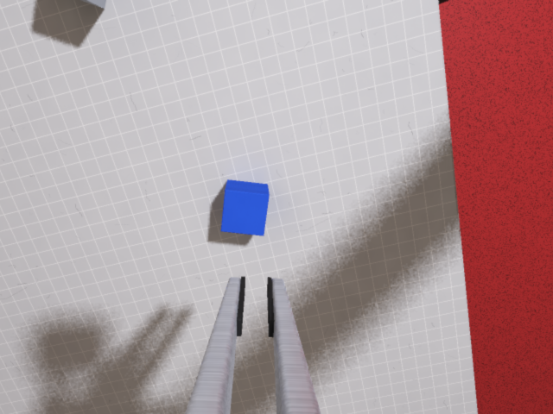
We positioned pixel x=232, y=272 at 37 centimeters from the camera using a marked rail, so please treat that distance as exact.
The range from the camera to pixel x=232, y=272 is 37 centimeters.
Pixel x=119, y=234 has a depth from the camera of 35 centimeters.
